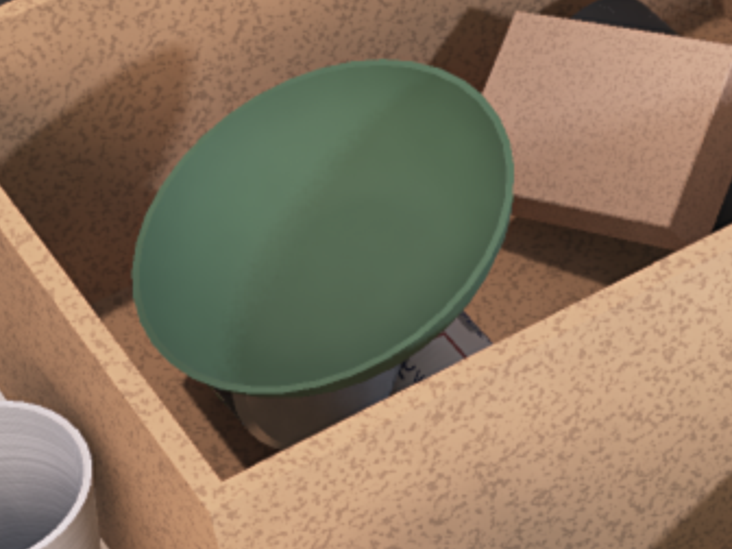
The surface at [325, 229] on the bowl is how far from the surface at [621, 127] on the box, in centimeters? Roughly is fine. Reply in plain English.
I get 16cm.
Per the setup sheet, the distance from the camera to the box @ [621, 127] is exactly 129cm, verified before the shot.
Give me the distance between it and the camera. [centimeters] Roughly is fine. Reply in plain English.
From what you told me, 129cm.
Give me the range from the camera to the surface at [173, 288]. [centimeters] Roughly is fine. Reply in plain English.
That's 119cm.
